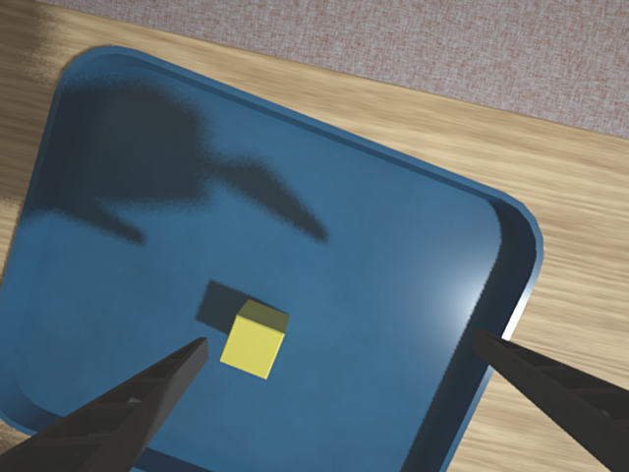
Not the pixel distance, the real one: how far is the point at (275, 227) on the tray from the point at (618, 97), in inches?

50.2 inches

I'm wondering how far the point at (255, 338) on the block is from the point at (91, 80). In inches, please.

7.4 inches

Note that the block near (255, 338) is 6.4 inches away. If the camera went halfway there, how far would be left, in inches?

3.2 inches

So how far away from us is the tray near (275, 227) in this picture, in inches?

7.3 inches

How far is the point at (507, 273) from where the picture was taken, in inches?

7.3 inches

